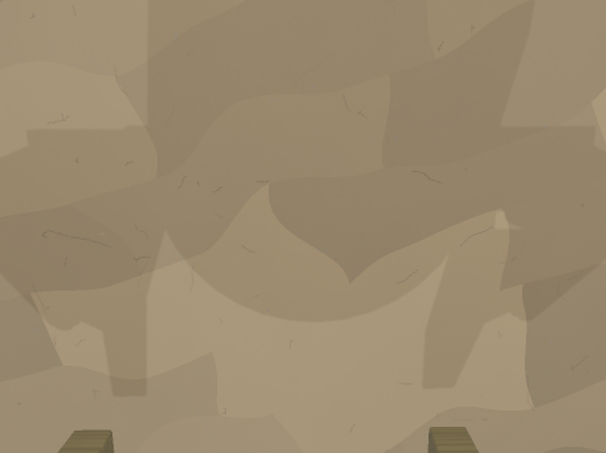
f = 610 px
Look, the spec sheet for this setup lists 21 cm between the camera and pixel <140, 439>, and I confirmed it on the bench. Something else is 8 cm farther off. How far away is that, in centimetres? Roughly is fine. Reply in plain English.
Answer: That comes to 29 cm.
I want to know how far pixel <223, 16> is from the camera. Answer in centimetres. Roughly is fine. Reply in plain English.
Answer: That's 18 cm.
